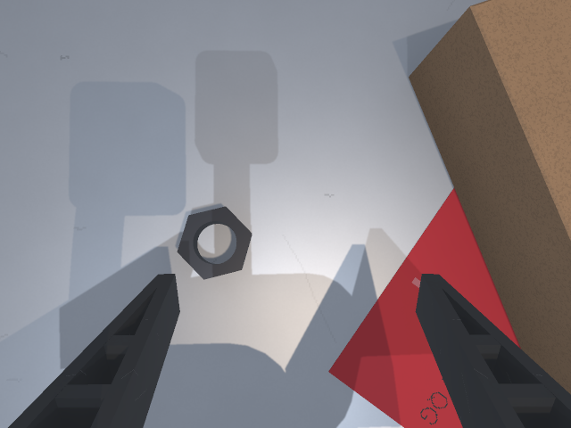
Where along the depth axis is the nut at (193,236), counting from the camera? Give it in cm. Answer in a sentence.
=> Relative to the camera, the nut at (193,236) sits at a depth of 16.7 cm.
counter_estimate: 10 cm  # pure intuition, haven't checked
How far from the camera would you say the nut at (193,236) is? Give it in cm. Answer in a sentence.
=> The camera sees the nut at (193,236) at a depth of 16.7 cm.
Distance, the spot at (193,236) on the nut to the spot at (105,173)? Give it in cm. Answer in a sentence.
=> The segment joining the spot at (193,236) on the nut and the spot at (105,173) has a length of 4.9 cm.
